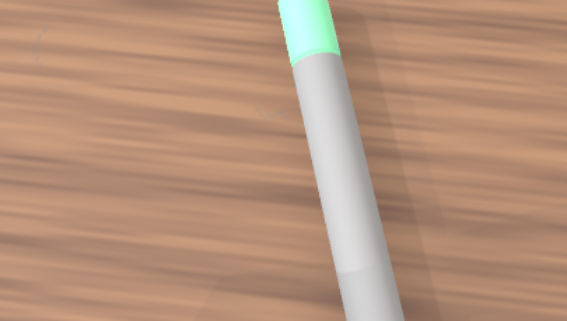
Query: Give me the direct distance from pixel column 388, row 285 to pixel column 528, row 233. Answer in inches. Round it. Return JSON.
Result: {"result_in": 1}
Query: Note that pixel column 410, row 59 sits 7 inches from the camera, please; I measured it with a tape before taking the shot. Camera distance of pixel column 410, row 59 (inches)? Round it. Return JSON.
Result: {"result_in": 7}
